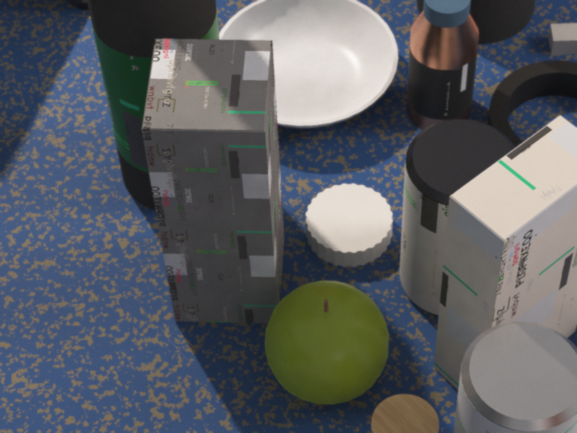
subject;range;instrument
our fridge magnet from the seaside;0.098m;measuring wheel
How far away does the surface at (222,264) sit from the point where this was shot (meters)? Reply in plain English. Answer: The camera is 0.861m from the surface at (222,264).
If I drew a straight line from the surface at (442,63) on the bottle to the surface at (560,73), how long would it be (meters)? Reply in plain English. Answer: About 0.104m apart.
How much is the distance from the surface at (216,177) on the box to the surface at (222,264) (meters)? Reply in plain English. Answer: approx 0.083m
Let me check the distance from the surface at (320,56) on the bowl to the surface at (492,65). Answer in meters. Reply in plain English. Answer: ~0.124m
